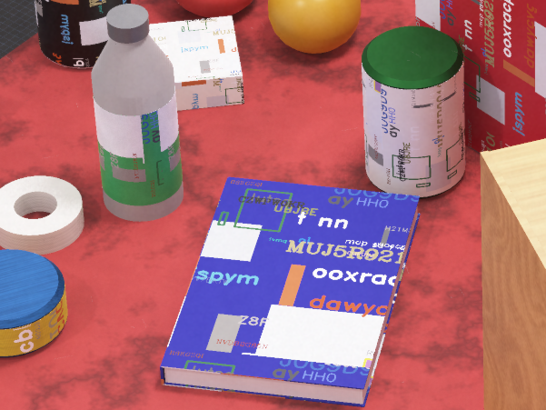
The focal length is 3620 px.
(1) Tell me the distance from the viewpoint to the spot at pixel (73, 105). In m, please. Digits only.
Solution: 2.77
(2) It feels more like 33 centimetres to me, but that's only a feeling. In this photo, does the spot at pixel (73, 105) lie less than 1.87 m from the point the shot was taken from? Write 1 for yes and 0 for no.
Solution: 0
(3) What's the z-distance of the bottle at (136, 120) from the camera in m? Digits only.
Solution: 2.6
